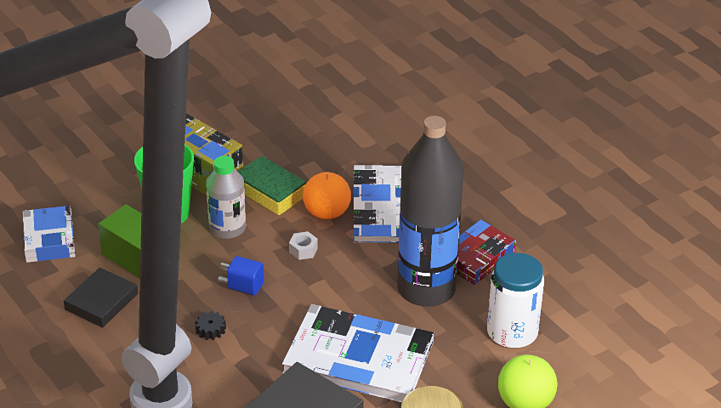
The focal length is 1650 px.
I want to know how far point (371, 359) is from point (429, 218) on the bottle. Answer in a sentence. My estimate is 0.2 metres.
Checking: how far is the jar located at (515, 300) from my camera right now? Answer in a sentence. Its depth is about 2.3 metres.
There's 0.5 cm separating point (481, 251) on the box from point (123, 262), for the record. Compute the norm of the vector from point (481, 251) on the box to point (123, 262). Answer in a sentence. I think there's been a mix-up: it looks like 0.5 metres, not 0.5 cm.
